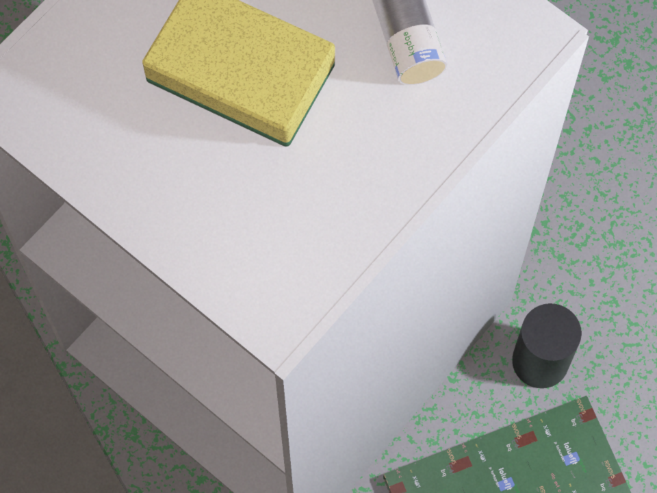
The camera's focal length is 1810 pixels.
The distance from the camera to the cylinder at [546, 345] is 1.59 m.
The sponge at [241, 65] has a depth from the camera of 1.15 m.
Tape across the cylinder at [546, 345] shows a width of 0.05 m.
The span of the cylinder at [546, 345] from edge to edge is 0.05 m.
